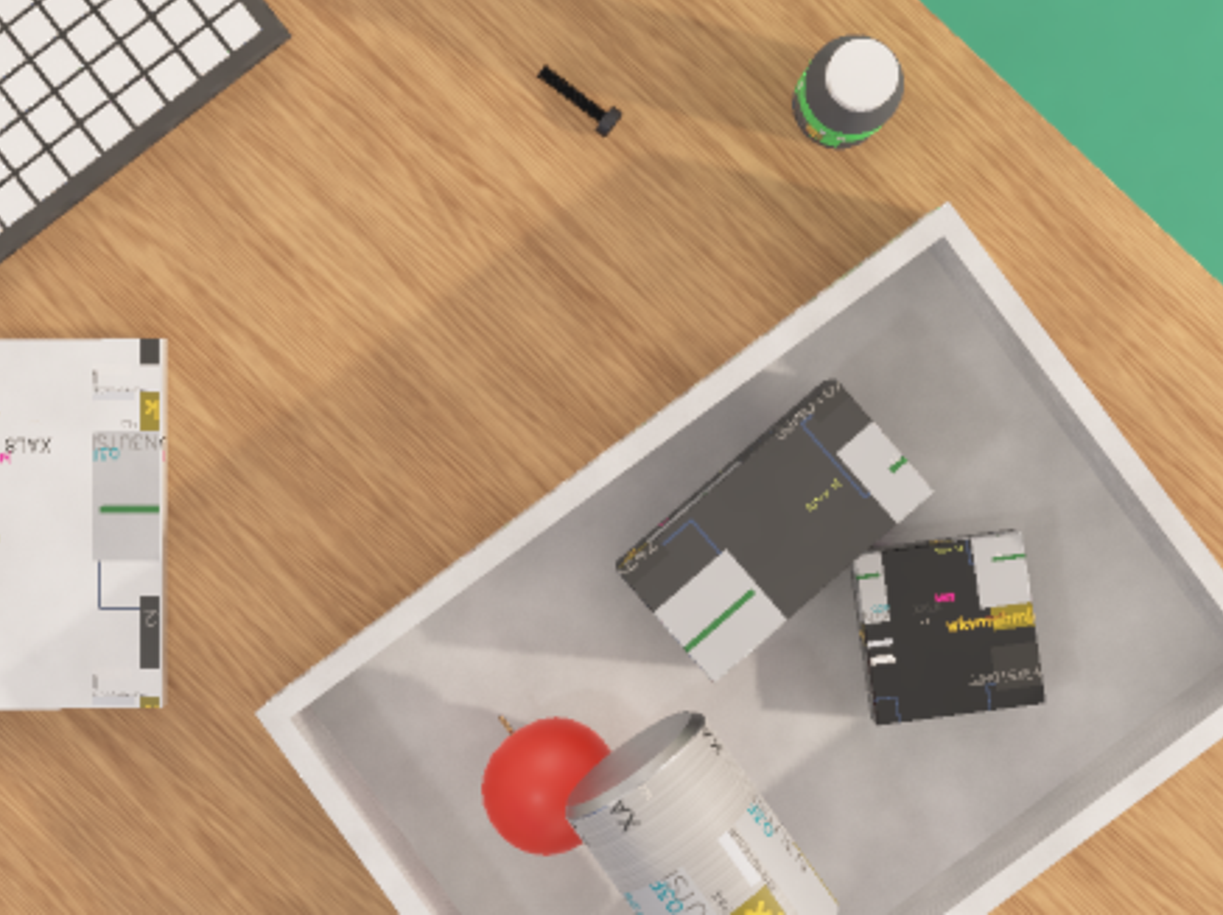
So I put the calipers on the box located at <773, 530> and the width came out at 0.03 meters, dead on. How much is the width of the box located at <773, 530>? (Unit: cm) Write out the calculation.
Actual size = 3.0 cm (your figure)
There's nothing to calculate: the width is 3.0 cm.
